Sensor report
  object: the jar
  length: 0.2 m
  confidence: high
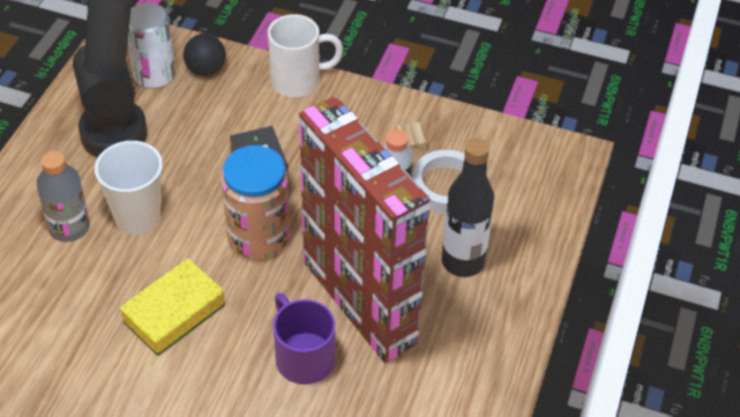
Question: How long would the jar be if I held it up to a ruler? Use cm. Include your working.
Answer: Actual size = 20.0 cm, as given
So the length is 20.0 cm.
